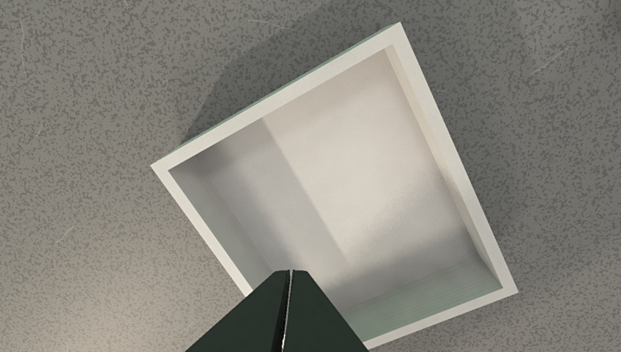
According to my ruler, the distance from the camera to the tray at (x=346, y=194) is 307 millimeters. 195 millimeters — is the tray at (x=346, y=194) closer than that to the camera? Nope
